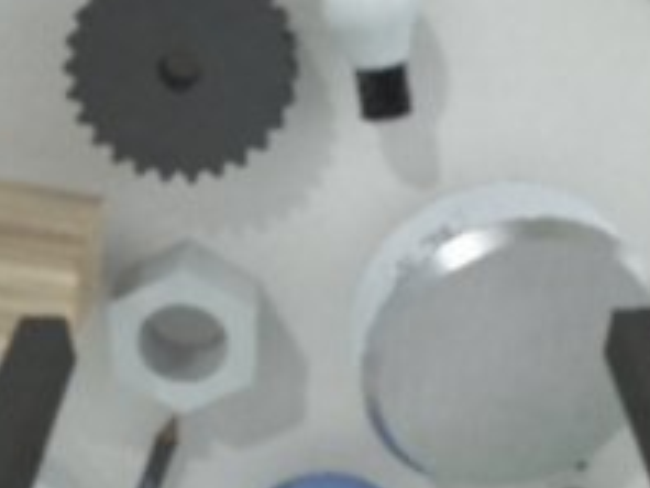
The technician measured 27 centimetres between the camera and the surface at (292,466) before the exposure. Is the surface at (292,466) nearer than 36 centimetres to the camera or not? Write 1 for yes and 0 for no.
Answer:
1
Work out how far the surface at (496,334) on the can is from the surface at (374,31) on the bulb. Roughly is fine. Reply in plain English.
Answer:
I get 8 centimetres.
